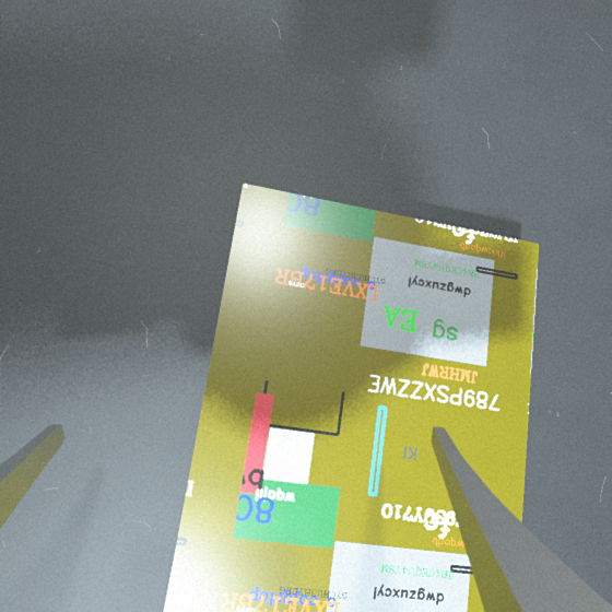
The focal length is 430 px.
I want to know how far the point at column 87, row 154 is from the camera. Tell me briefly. Around 18.9 centimetres.
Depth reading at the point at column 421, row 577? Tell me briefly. It's about 16 centimetres away.
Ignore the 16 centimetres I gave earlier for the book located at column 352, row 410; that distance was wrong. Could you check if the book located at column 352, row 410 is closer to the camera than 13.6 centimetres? No
